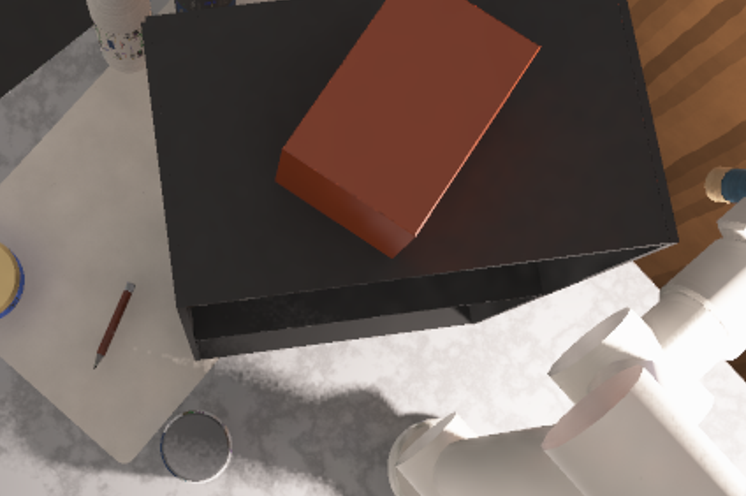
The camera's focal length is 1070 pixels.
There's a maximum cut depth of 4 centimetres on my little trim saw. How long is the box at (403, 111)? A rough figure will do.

approximately 14 centimetres

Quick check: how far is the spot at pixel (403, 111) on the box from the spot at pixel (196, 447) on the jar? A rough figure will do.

approximately 52 centimetres

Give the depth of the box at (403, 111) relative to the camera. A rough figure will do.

approximately 56 centimetres

